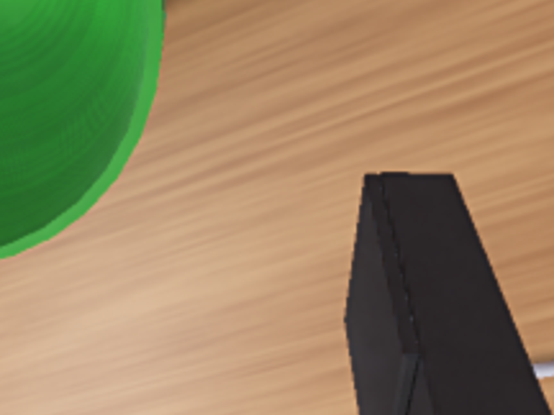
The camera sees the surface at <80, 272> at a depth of 10.8 inches.
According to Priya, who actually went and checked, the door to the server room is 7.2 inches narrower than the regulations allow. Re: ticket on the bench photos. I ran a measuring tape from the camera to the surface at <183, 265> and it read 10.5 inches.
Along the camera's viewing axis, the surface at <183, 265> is 10.5 inches out.
